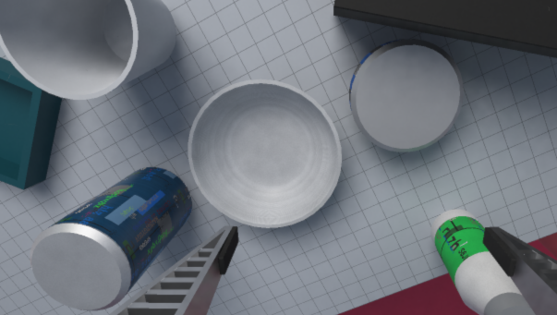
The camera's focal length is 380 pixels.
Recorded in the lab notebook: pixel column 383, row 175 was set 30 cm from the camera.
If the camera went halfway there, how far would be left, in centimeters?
15 cm

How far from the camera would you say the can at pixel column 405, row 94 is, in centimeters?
24.9 cm

